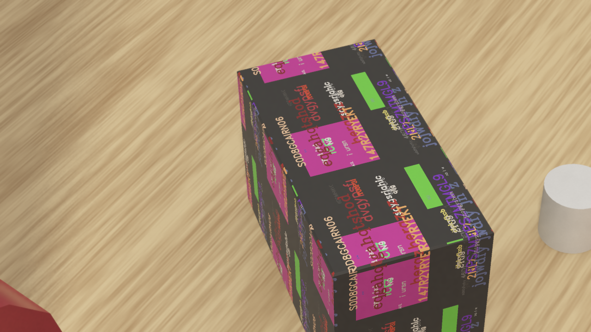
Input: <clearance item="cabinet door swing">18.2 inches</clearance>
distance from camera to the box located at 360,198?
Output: 18.7 inches.
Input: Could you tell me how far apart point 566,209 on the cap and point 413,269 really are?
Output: 4.2 inches.
